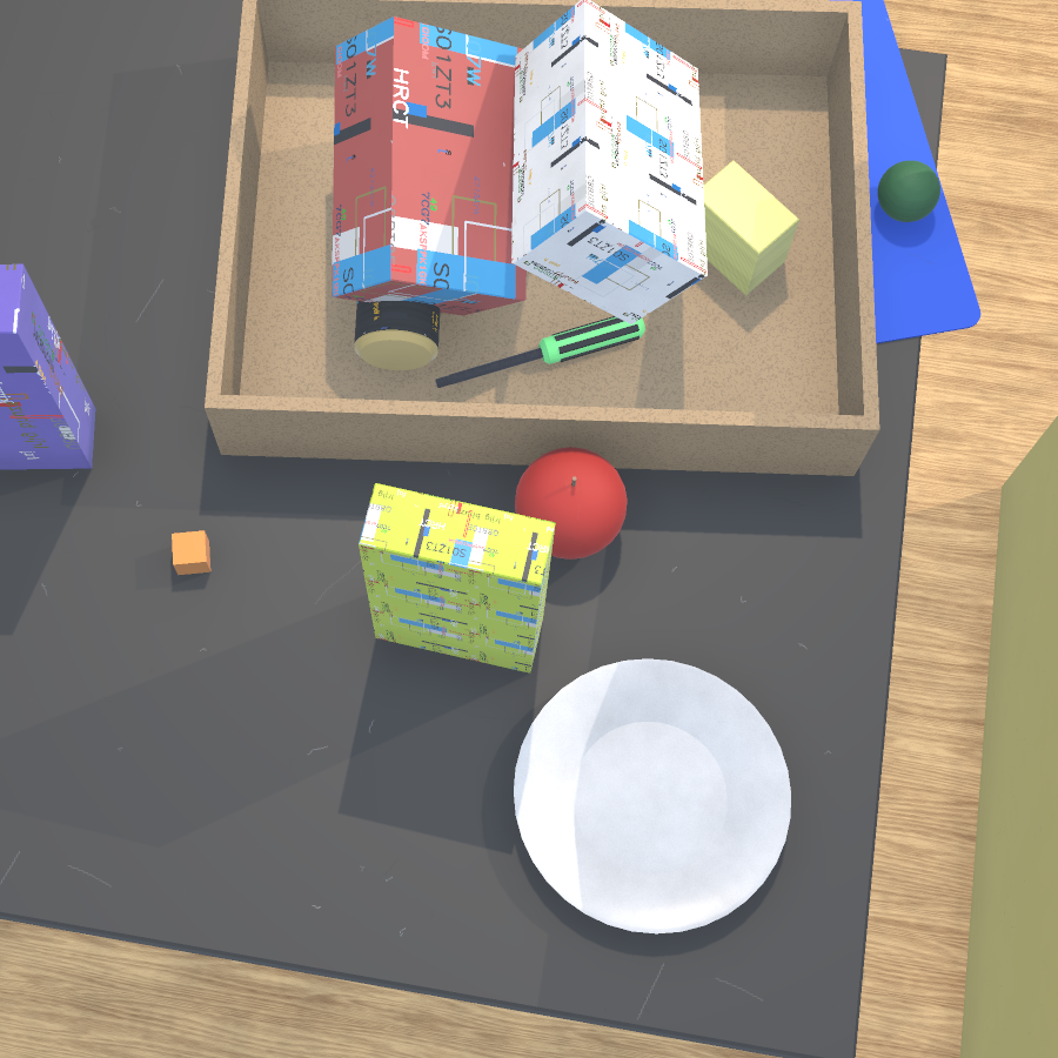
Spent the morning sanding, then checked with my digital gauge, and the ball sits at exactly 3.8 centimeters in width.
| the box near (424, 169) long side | 16.3 centimeters |
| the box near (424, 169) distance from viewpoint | 104.7 centimeters |
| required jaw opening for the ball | 3.8 centimeters |
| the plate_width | 16 centimeters |
